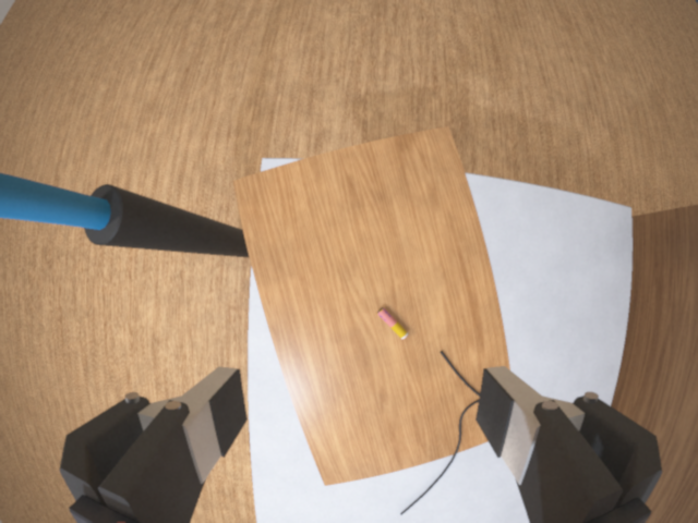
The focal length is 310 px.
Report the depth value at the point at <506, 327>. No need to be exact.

The point at <506, 327> sits about 36 centimetres away.

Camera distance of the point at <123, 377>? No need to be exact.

I'd say 109 centimetres.

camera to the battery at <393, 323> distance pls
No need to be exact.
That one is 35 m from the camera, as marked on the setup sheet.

I think there's been a mix-up: it looks like 35 centimetres, not 35 m.

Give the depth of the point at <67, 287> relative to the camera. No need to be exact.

Its depth is about 109 centimetres.

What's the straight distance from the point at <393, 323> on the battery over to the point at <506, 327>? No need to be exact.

It's about 15 centimetres.

